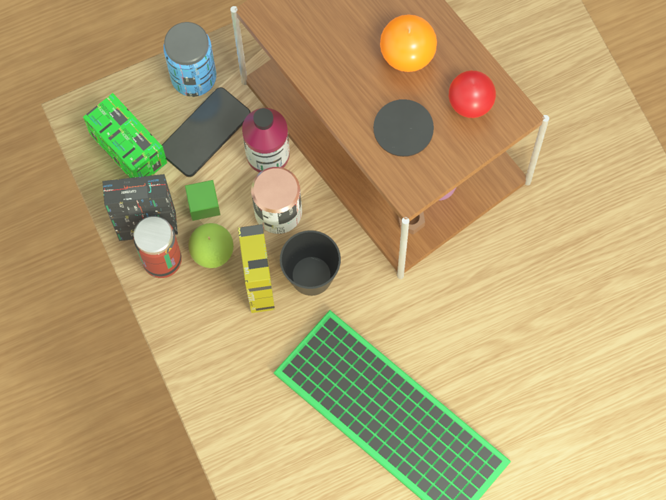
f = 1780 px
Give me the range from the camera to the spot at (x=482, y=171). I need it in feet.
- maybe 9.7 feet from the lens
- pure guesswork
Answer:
9.1 feet
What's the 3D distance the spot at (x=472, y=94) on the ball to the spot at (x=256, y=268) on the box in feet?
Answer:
1.3 feet
